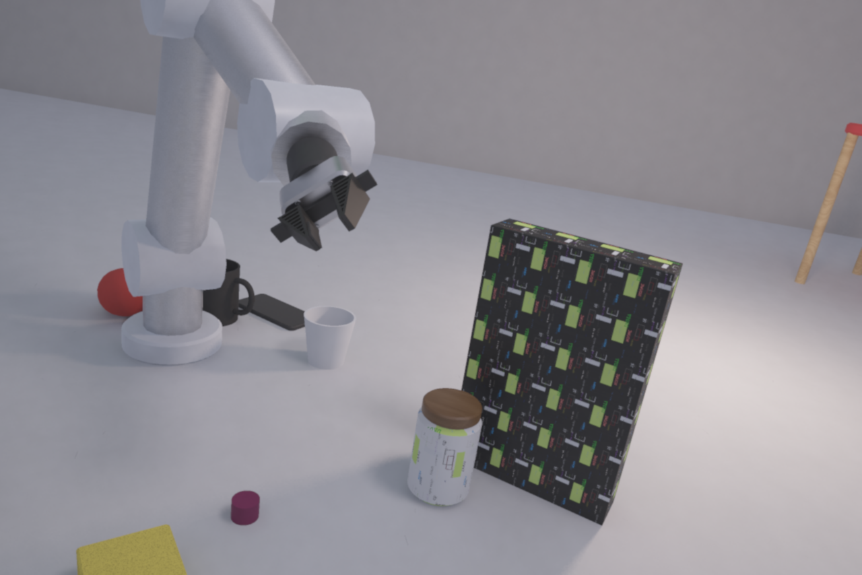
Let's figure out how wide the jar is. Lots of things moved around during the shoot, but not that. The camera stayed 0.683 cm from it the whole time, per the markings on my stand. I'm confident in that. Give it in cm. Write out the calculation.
0.683 cm can't be right, so I'll go by the picture.
Depth: about 68.3 cm
Endpoints: (413, 441), (475, 452)
Apparent size = sqrt((475 - 413)^2 + (452 - 441)^2) = 63 px
Focal length: about 630 px
True size = depth * apparent size / focal length = 68.3 * 63 / 630 = 6.8 cm
